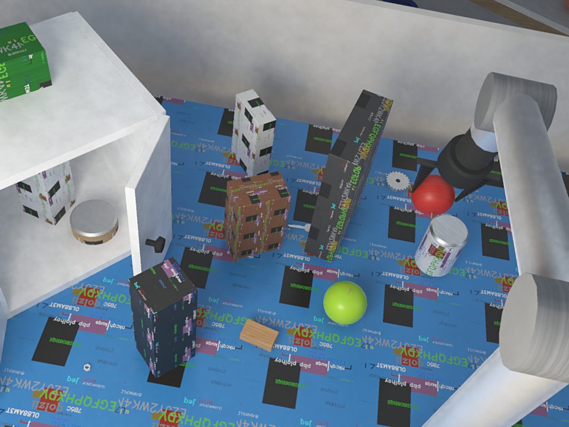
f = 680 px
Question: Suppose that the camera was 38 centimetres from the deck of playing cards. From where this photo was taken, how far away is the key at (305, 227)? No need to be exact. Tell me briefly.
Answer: Measured from the camera, the key at (305, 227) is 135 centimetres away.

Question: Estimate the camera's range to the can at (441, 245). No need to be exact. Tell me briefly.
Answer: Relative to the camera, the can at (441, 245) sits at a depth of 124 centimetres.

